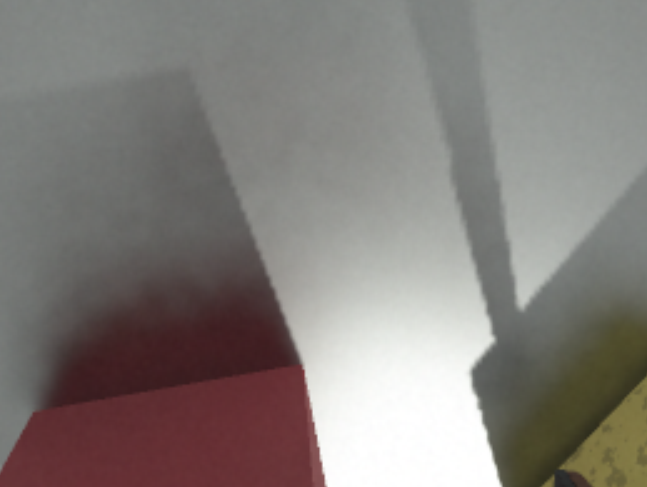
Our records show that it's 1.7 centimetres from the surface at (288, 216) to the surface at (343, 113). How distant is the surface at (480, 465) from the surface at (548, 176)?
5 centimetres
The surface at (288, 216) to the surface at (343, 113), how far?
1.7 centimetres
